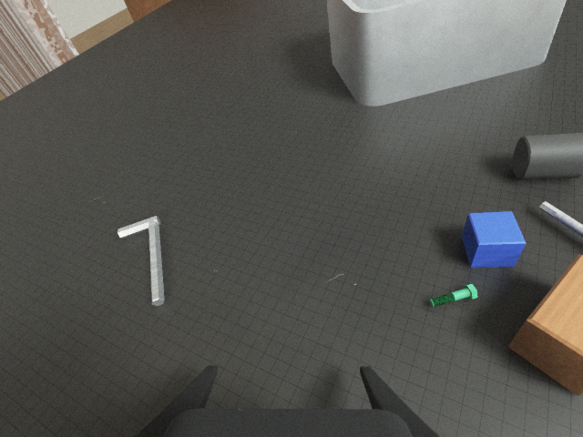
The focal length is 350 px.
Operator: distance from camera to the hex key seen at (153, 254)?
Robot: About 254 millimeters.
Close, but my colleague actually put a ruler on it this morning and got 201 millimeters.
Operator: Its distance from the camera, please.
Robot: 201 millimeters.
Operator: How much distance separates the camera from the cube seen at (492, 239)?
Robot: About 154 millimeters.
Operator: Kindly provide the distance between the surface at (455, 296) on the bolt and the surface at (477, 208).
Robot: About 61 millimeters.
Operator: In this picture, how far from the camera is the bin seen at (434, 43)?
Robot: About 245 millimeters.
